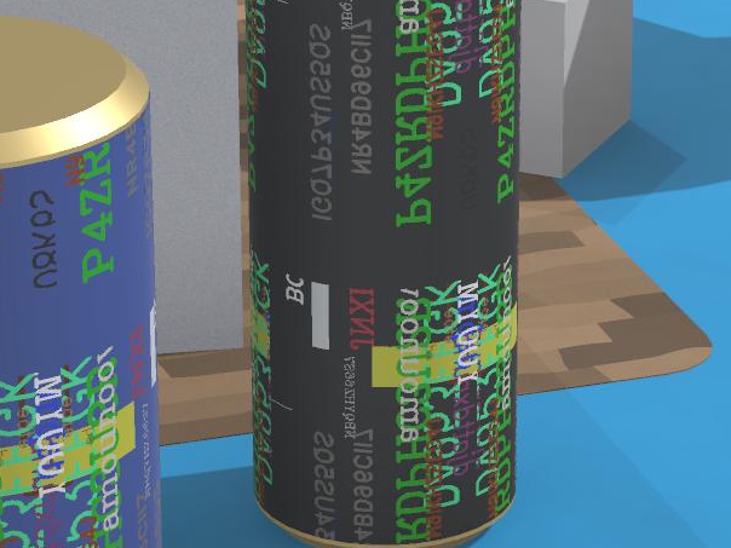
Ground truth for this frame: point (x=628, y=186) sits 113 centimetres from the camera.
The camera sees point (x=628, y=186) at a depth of 113 centimetres.
